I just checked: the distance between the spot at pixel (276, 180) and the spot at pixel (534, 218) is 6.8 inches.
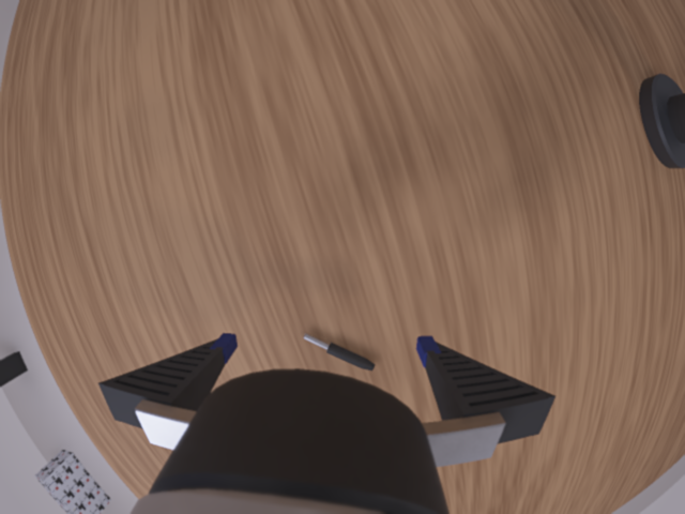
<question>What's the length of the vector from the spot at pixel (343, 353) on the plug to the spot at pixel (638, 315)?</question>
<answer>10.9 inches.</answer>
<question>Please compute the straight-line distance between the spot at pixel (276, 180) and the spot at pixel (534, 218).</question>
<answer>6.8 inches.</answer>
